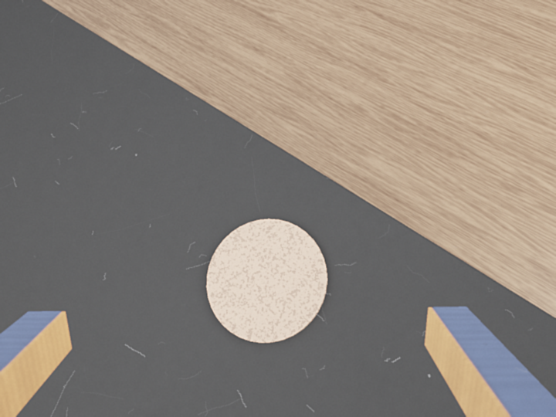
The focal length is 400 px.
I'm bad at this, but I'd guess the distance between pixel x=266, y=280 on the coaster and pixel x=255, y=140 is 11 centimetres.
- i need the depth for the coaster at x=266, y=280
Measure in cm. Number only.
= 29.8
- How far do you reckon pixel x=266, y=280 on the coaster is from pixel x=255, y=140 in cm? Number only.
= 12.3
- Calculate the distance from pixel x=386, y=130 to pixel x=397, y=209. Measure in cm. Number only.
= 27.8
